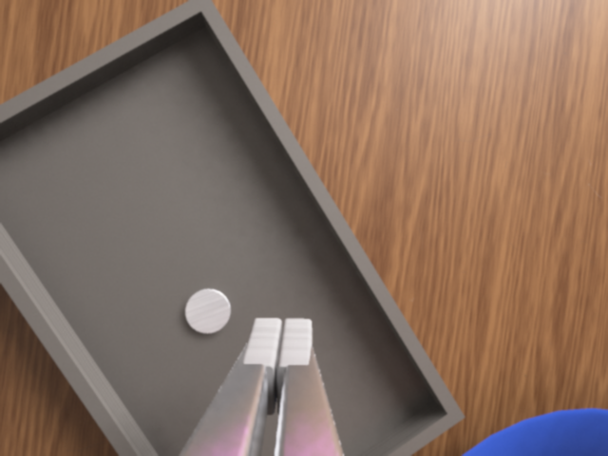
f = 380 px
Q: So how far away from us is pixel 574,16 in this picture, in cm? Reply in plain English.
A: Close to 22.2 centimeters.
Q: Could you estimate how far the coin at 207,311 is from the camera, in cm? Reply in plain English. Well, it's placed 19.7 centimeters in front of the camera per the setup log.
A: From what you told me, 19.7 centimeters.
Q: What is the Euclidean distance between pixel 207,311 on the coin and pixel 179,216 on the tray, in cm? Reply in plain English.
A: It comes to 5.2 centimeters.
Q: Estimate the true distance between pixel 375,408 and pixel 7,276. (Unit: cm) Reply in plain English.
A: It comes to 19.7 centimeters.
